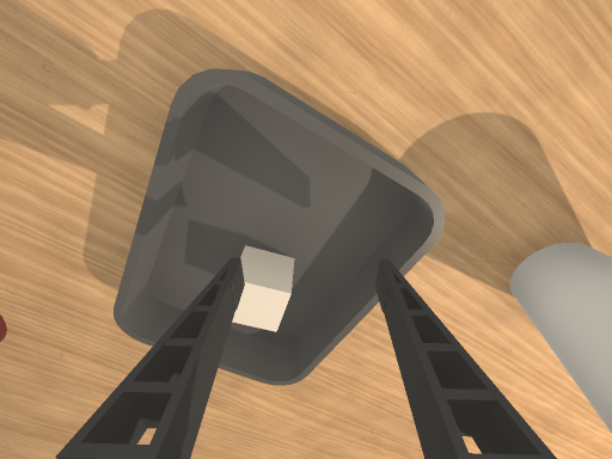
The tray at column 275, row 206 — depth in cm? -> 16.3 cm
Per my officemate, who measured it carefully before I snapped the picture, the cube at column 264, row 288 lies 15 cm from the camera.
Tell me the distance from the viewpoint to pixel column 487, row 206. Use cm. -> 16.3 cm
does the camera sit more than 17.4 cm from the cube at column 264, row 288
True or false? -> false
